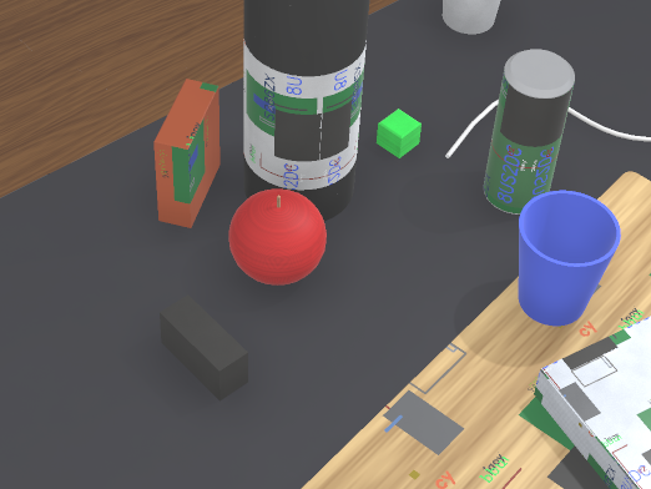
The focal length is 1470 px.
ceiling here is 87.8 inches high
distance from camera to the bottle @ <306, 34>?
39.4 inches.
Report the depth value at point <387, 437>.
40 inches.
